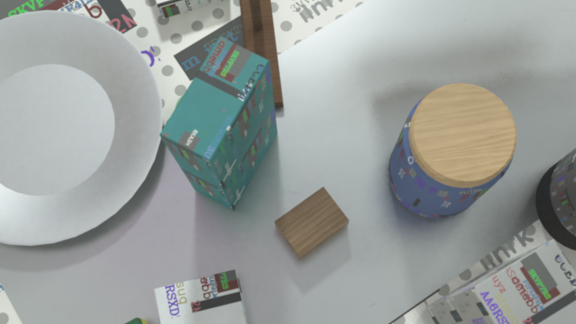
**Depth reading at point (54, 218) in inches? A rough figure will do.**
25 in.

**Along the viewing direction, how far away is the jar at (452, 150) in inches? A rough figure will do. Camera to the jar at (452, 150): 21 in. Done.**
21 in.

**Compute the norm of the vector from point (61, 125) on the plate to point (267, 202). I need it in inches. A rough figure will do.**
8 in.

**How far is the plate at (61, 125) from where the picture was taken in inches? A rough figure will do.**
26 in.

